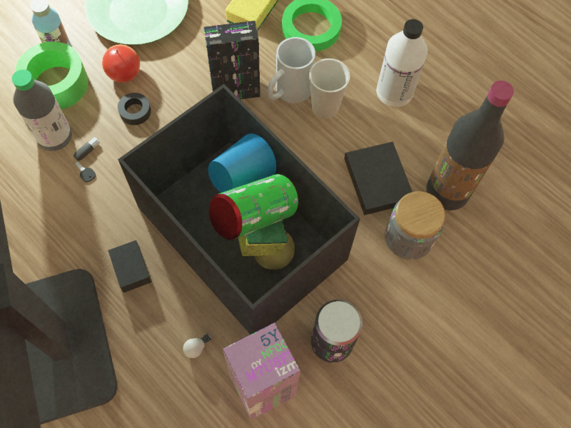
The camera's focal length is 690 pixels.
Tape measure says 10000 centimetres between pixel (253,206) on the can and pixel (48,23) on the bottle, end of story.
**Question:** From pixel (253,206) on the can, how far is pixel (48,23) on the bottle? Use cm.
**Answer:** About 56 centimetres, going by the photo. Is 10000 centimetres a typo?

